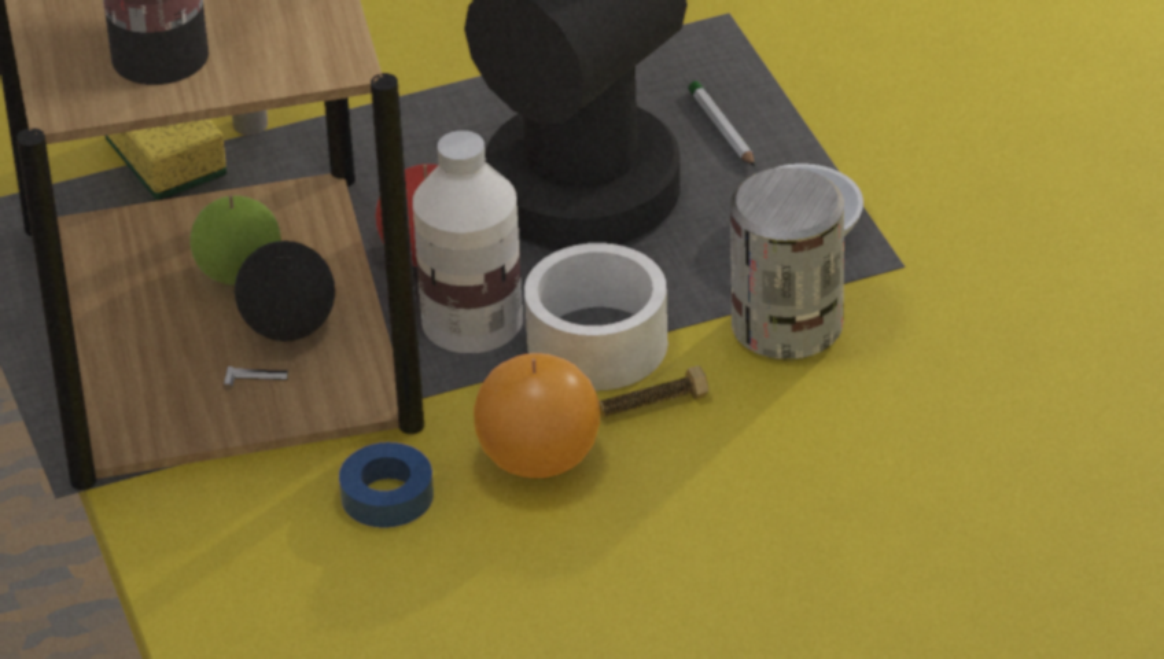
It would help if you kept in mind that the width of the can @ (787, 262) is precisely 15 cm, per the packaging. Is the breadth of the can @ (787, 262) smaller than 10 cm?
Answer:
no
